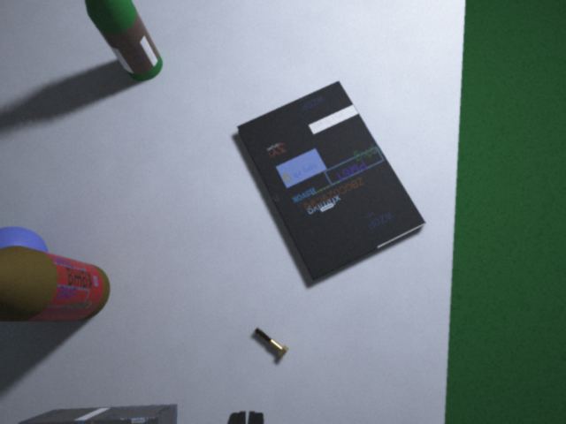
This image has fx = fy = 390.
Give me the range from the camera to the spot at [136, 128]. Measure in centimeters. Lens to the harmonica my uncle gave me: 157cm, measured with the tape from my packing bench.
45.4 cm.
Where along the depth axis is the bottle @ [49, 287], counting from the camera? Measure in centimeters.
30.5 cm.
